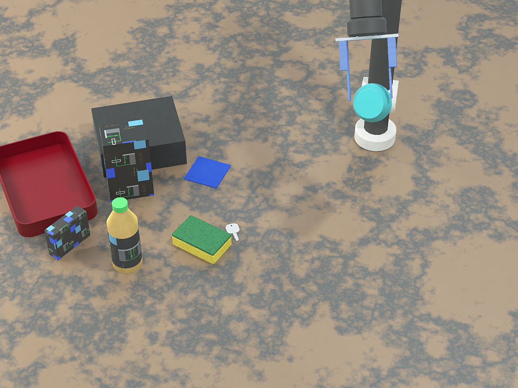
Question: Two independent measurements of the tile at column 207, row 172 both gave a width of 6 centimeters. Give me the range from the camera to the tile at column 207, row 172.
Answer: 178 centimeters

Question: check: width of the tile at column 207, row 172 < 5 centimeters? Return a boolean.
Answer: False

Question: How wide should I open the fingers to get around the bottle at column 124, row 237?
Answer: 5 centimeters

